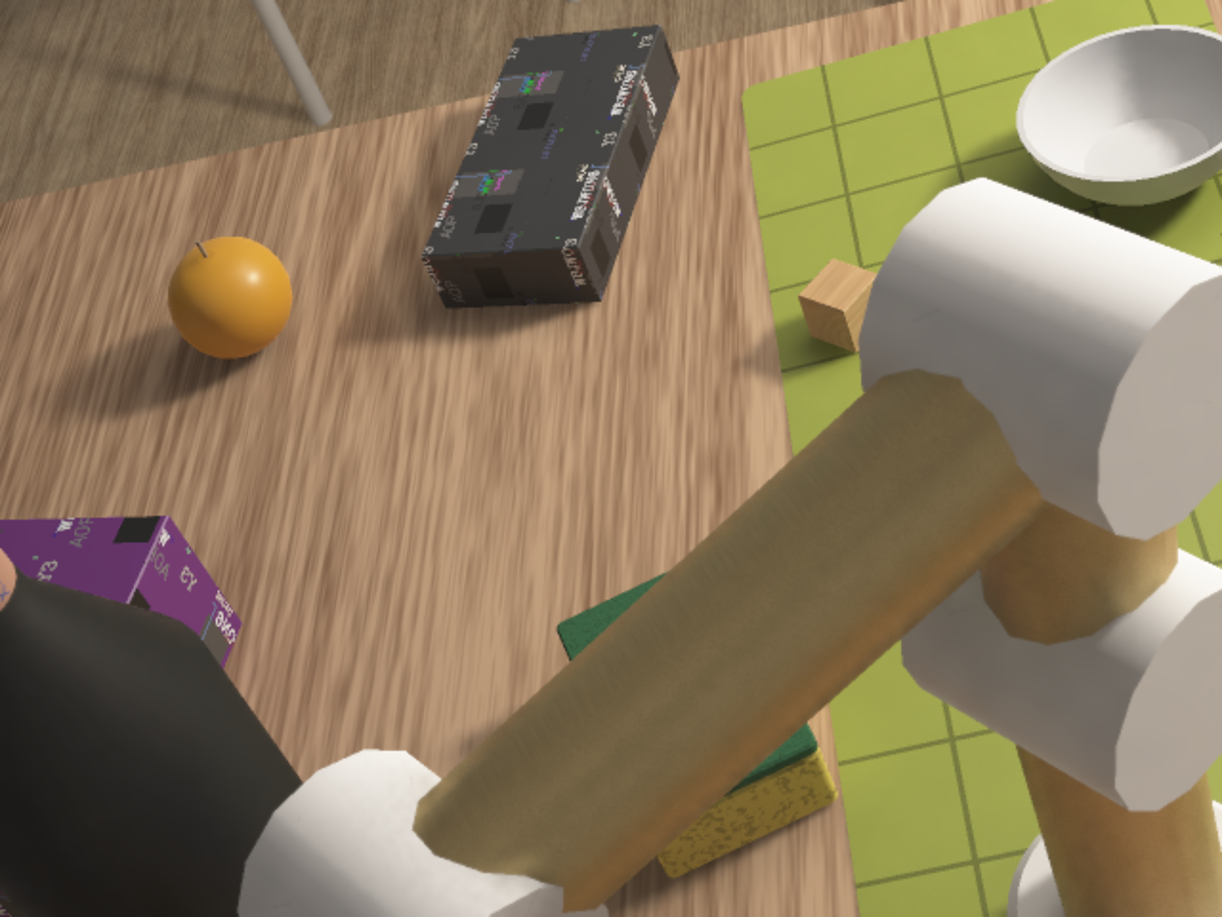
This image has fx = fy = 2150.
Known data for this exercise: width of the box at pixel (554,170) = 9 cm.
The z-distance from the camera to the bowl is 99 cm.
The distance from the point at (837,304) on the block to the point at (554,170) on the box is 18 cm.
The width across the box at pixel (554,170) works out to 9 cm.
